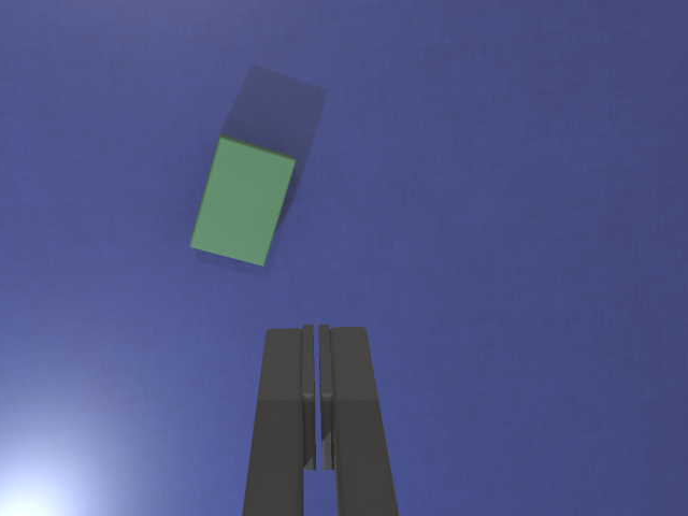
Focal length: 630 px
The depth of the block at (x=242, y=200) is 314 mm.
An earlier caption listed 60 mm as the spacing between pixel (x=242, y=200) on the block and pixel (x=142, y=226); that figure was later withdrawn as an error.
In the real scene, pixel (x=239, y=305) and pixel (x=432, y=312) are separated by 114 mm, point to point.
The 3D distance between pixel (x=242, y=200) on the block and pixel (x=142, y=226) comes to 59 mm.
